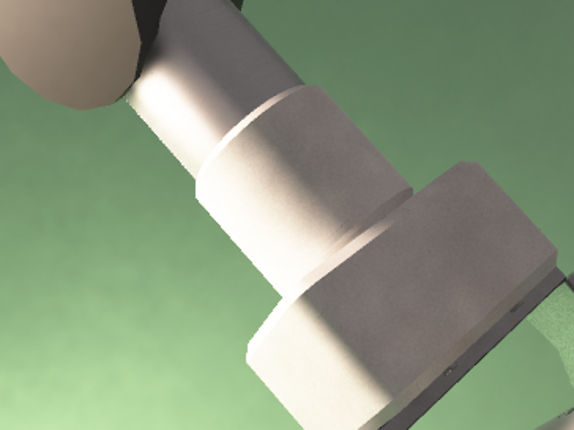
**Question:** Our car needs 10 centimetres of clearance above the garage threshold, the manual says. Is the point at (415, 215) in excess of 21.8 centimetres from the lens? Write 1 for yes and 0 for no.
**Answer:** 1

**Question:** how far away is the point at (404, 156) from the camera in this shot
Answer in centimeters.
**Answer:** Approximately 98.2 centimetres.

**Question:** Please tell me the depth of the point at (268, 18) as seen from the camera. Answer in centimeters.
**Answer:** Approximately 123.4 centimetres.

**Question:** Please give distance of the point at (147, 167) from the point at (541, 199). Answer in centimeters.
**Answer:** Approximately 37.8 centimetres.

